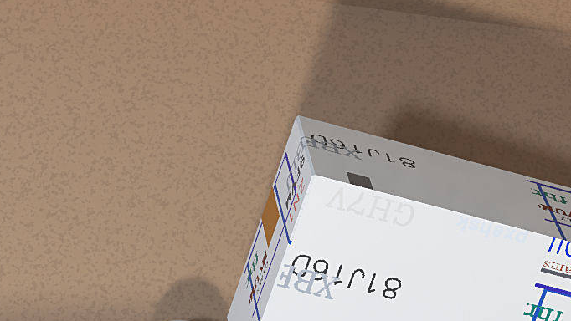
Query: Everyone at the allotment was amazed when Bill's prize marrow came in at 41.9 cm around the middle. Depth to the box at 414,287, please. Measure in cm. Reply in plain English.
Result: 82.7 cm, roughly.
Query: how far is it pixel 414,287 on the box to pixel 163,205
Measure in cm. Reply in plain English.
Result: Around 13 cm.
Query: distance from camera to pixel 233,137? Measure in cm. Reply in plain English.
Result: 93.5 cm, roughly.
